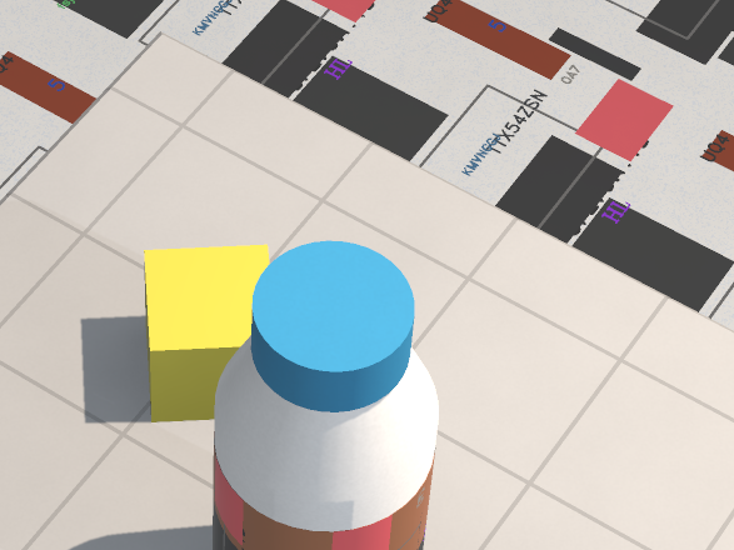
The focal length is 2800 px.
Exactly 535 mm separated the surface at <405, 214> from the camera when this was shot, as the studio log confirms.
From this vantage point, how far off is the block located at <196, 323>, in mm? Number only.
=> 490
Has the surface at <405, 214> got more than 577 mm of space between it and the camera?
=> No.
